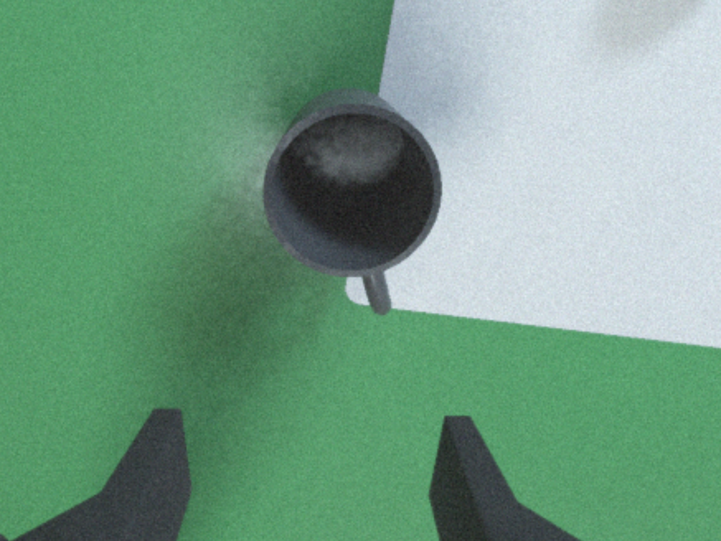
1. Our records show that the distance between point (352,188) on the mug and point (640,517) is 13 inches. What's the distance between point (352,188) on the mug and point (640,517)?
13 inches.
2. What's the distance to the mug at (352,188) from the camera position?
8.2 inches.
